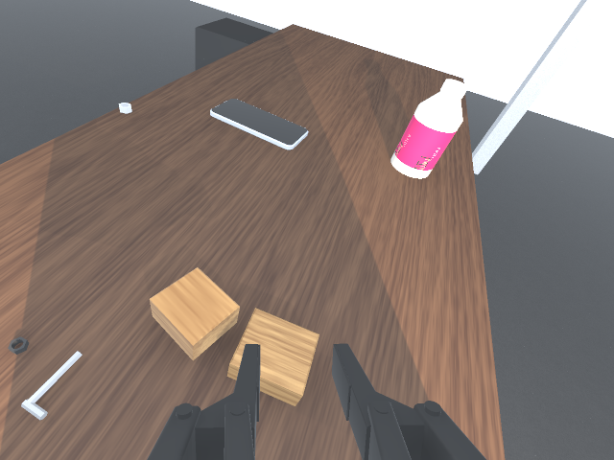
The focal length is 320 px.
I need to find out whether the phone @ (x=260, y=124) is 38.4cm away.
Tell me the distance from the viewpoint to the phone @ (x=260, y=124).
~49.6cm.
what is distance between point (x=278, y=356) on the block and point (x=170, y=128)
~36.4cm.
